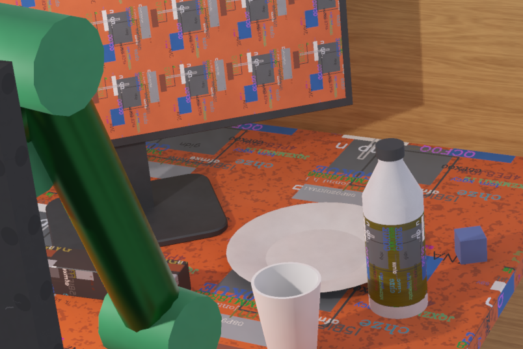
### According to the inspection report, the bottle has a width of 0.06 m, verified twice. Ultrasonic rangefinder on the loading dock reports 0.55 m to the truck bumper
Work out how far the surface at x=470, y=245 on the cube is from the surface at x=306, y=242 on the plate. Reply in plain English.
It comes to 0.19 m.

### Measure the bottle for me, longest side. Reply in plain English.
0.19 m.

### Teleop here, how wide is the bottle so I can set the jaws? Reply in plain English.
0.06 m

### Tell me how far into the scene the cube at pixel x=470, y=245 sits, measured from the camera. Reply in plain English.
The depth is 1.5 m.

